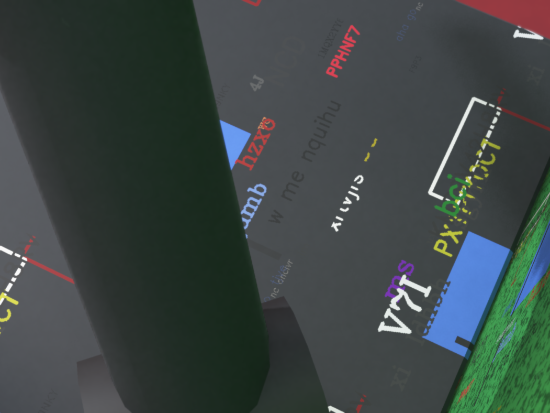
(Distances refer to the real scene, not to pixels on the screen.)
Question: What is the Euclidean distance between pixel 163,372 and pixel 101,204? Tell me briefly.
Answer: About 5 centimeters.

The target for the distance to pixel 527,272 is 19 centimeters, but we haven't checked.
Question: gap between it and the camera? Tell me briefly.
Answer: About 38 centimeters from the camera.

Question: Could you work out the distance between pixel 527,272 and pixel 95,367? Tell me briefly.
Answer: approx 17 centimeters

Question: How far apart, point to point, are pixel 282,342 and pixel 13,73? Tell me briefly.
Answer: The distance is about 11 centimeters.

